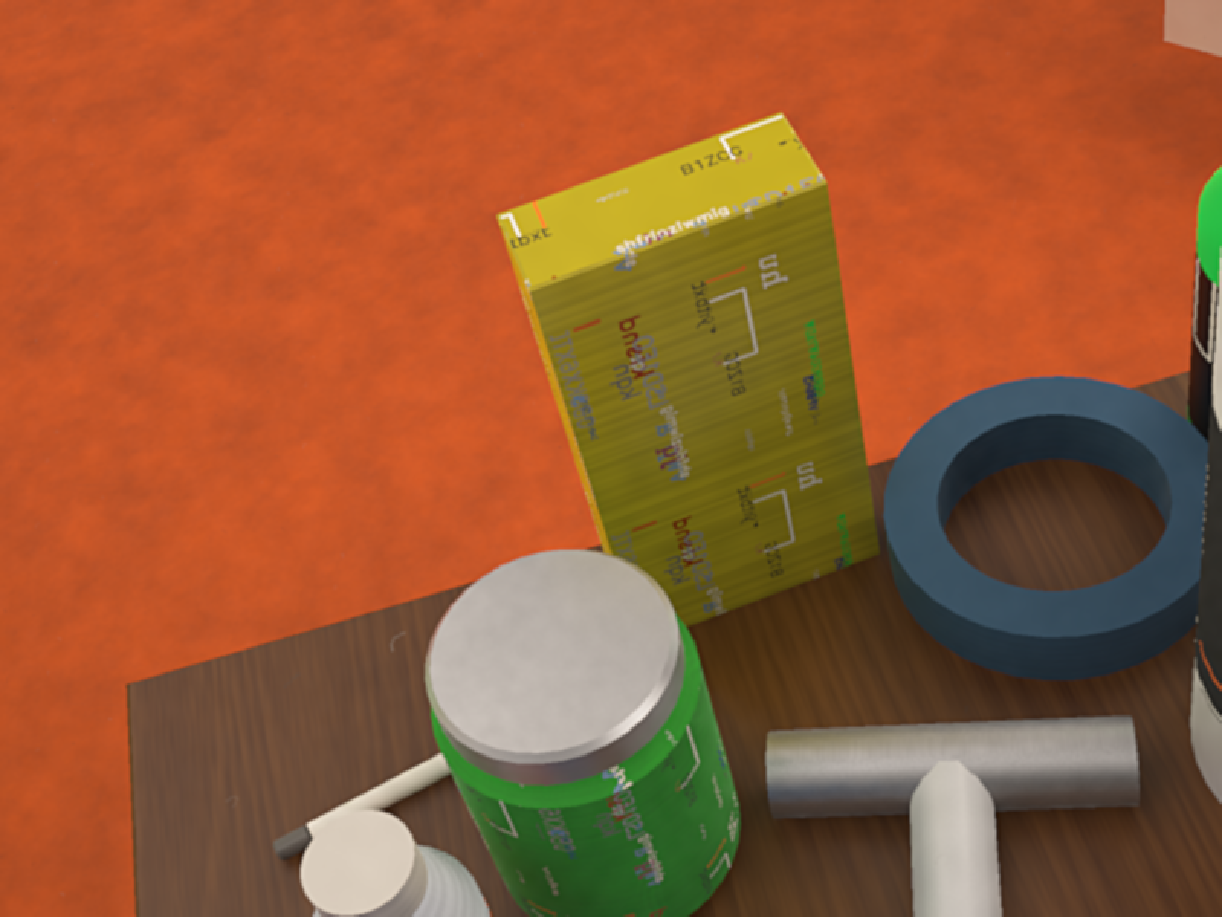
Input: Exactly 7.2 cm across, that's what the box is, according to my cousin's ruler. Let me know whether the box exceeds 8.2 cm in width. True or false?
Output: False.
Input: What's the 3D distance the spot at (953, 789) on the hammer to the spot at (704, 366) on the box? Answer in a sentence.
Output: The segment joining the spot at (953, 789) on the hammer and the spot at (704, 366) on the box has a length of 11.6 cm.
